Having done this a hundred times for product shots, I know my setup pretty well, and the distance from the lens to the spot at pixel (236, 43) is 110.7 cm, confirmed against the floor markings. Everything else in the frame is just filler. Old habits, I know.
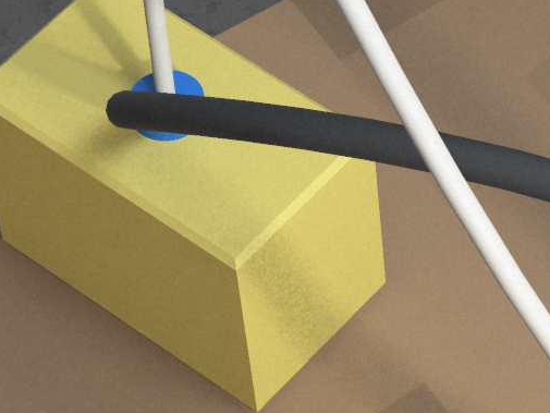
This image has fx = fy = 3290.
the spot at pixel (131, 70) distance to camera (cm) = 100.1
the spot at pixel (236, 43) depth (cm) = 110.7
